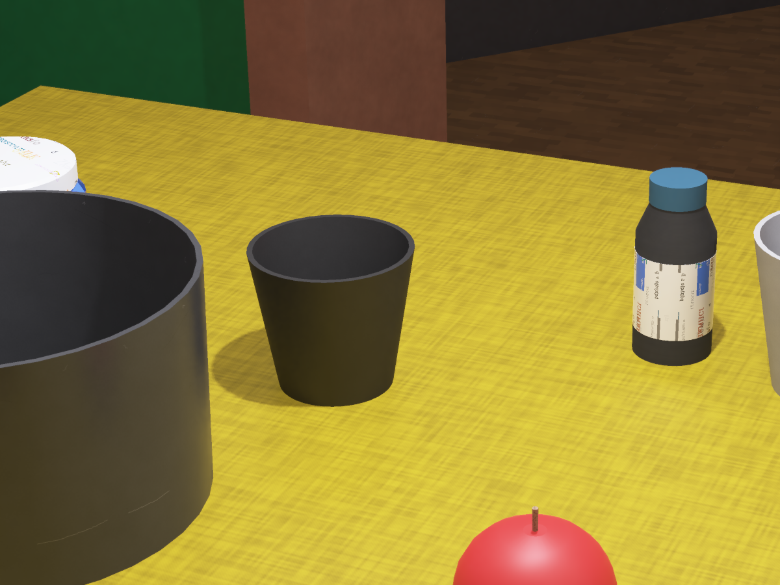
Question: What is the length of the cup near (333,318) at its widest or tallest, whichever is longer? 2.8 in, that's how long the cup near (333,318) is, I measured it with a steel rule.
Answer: 2.8 in

